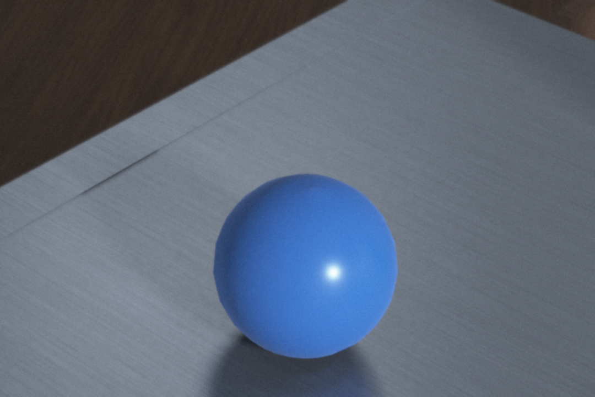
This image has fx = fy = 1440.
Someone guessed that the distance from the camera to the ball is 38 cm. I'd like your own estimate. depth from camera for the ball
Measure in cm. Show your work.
Physical span: about 4.2 cm
Endpoints: (240, 330), (370, 201)
Span in pixels = sqrt((370 - 240)^2 + (330 - 201)^2) = 183 px
Depth = focal length * physical span / span in pixels = 1440 * 4.2 / 183 = 33.0 cm
